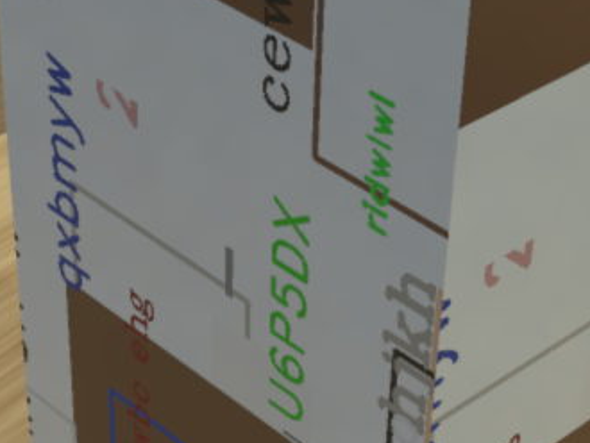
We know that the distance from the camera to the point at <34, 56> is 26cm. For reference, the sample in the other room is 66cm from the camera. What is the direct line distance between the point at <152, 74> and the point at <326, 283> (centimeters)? 3.7
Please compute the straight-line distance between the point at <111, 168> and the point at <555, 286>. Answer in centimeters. 6.6
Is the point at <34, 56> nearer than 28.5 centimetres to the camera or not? yes
